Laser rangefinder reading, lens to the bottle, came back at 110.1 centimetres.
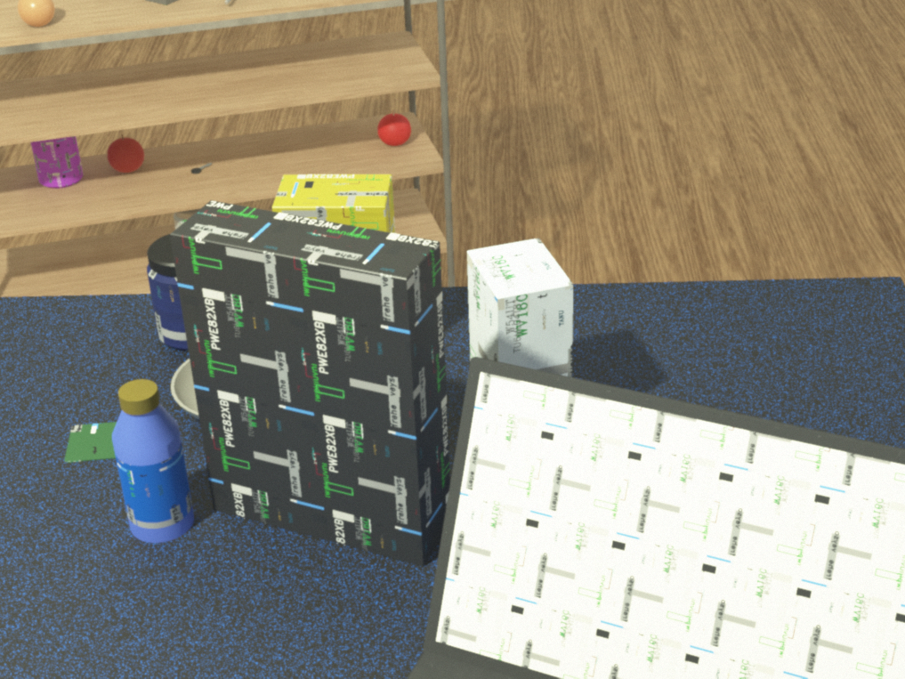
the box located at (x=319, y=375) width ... 20.2 centimetres
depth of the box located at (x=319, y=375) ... 104.7 centimetres
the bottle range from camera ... 110.1 centimetres
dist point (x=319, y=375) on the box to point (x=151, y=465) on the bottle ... 16.3 centimetres
